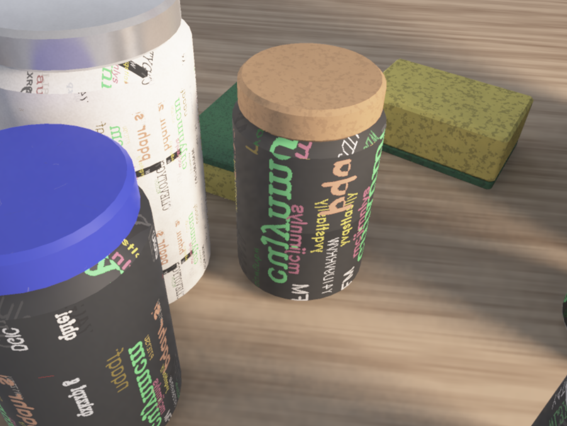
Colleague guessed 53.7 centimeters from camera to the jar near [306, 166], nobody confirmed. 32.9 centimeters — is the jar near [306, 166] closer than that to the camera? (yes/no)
yes
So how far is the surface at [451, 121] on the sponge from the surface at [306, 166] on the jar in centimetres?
16.7
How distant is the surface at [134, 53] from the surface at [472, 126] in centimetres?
23.2
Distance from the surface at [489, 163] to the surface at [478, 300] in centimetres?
10.3
